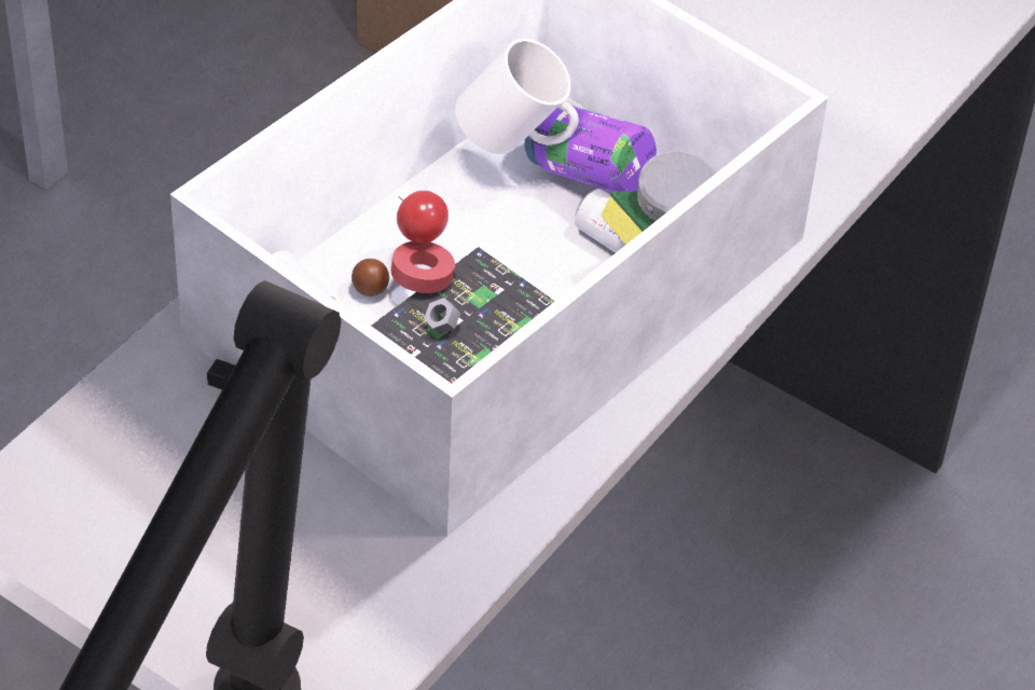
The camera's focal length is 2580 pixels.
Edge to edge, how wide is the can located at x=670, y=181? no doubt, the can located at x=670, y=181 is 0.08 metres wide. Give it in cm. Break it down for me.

Actual size: about 8.0 cm, as given
Answer: 8.0 cm
